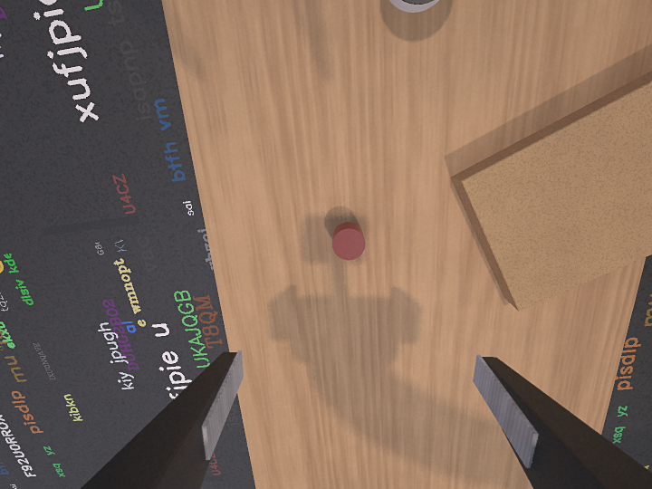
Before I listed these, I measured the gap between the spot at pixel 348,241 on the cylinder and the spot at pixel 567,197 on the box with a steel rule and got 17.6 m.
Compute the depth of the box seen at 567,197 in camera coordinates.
25.1 cm
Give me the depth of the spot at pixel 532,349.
32.6 cm
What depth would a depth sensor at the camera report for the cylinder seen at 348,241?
27.4 cm
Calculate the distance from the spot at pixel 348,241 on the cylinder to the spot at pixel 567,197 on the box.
17.6 m can't be right. It looks like about 17.6 cm.
